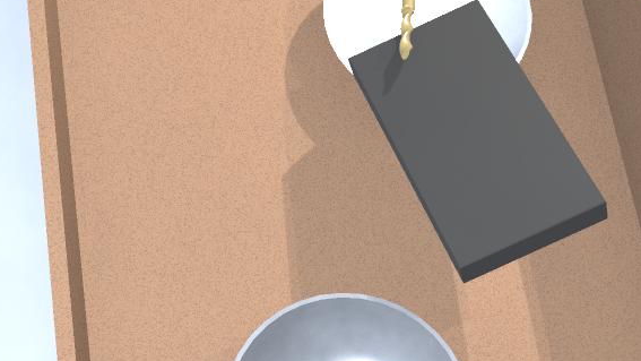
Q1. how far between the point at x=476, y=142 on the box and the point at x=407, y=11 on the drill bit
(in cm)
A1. 12 centimeters

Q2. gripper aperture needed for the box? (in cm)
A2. 9.7 centimeters

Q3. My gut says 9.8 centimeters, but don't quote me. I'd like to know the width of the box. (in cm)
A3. 9.7 centimeters

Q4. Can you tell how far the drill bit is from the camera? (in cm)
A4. 92.7 centimeters

